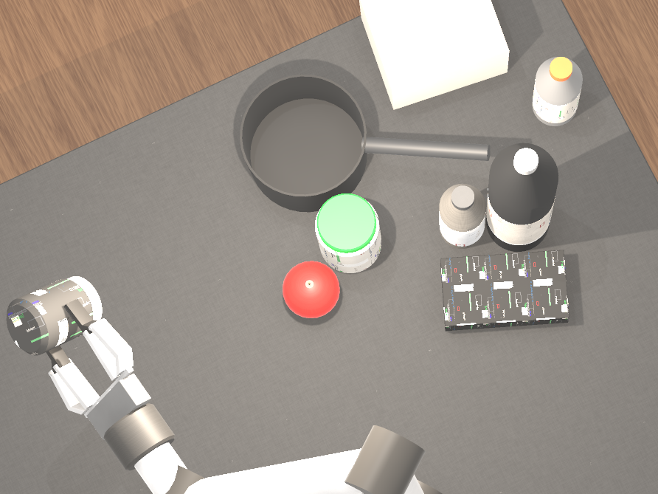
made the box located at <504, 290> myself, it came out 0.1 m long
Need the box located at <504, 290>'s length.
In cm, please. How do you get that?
Physical size ≈ 10.0 cm (as stated)
There's nothing to calculate: the length is 10.0 cm.
